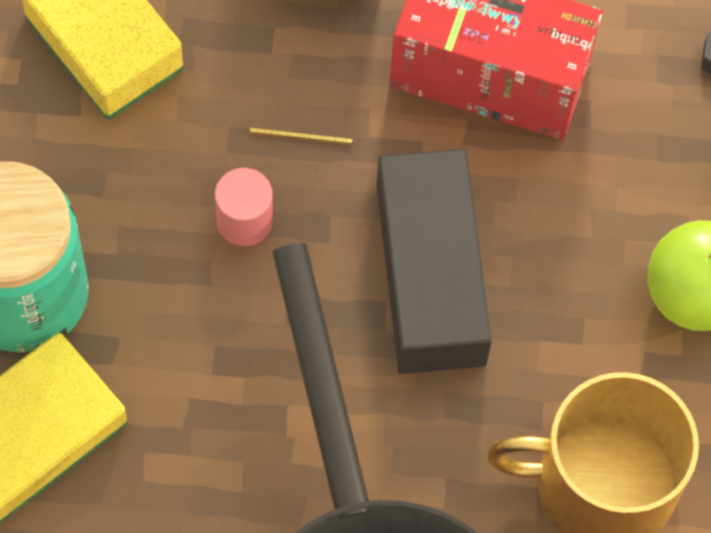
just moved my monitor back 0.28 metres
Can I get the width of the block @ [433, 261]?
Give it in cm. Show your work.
Distance ~ 167.5 cm
Edge pixels: (386, 266), (479, 255)
Size in the image = sqrt((479 - 386)**2 + (266 - 255)**2) = 94 px
Focal length ~ 2570 px
True size = distance * size in the image / focal length = 167.5 * 94 / 2570 = 6.1 cm
